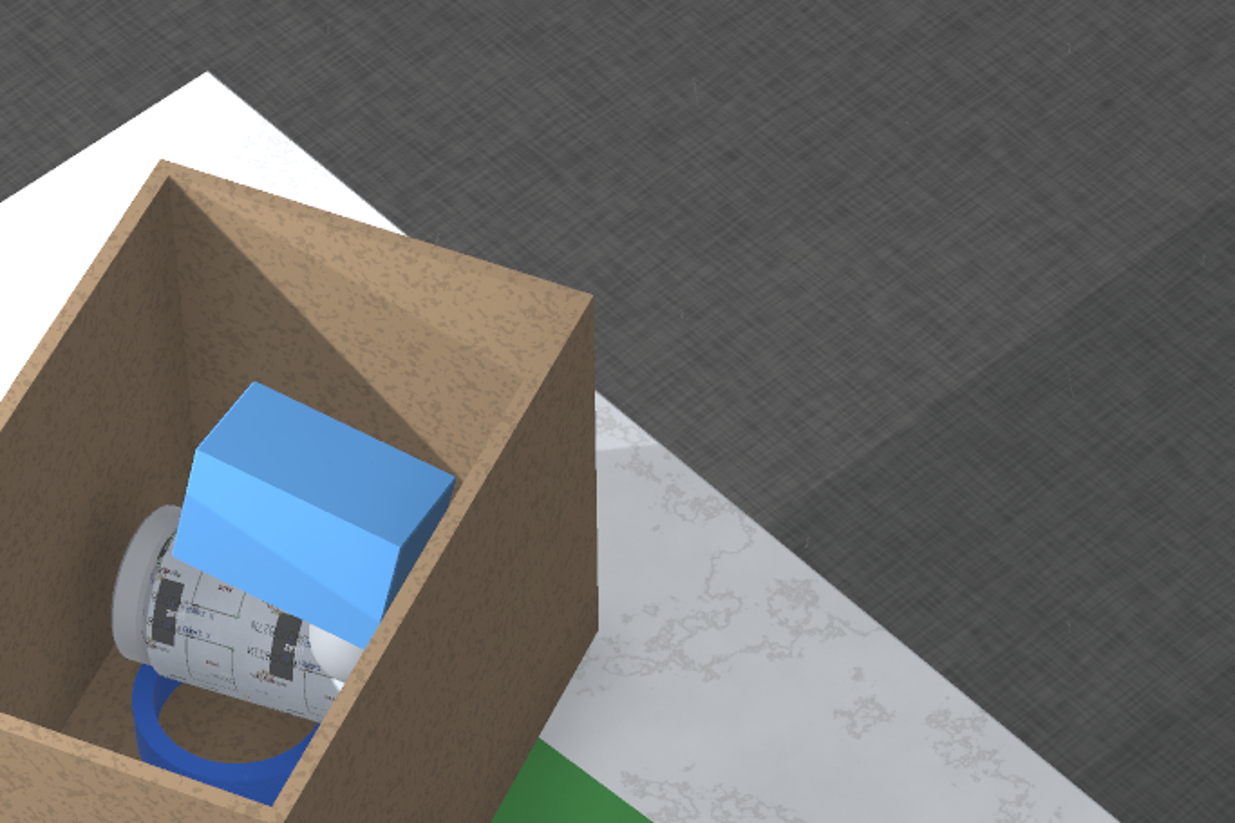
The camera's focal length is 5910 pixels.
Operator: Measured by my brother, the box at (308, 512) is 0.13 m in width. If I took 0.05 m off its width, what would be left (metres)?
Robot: 0.08 m.
